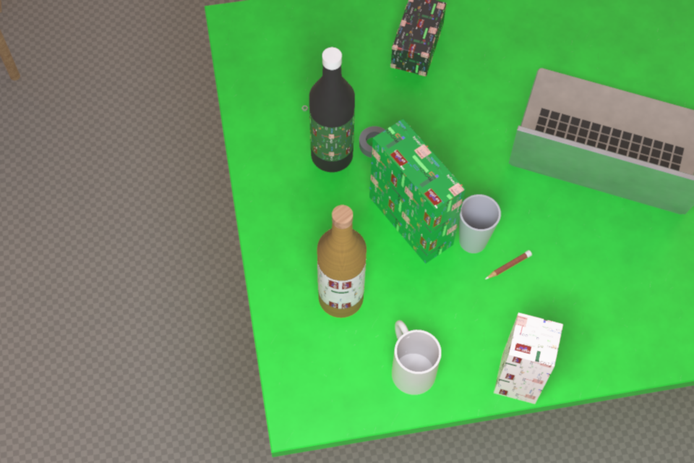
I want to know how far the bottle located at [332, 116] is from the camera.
Approximately 1.84 metres.
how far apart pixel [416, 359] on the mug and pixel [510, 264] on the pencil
Approximately 0.24 metres.
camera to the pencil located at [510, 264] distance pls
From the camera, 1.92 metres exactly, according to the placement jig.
1.92 metres.
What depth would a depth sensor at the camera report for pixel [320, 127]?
Approximately 1.88 metres.
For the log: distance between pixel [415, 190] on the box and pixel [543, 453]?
Approximately 1.16 metres.
